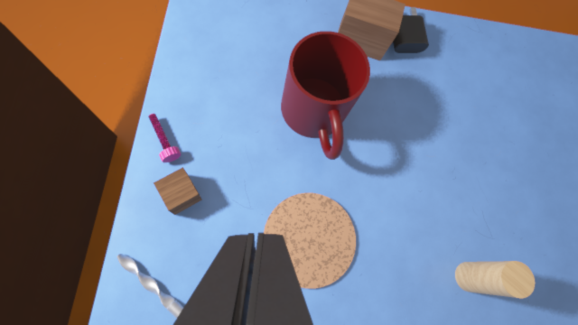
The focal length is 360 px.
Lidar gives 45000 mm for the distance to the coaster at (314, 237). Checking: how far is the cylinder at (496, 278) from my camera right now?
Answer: About 296 mm.
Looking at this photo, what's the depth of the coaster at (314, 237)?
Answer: I think there's been a mix-up: it looks like 347 mm, not 45000 mm.
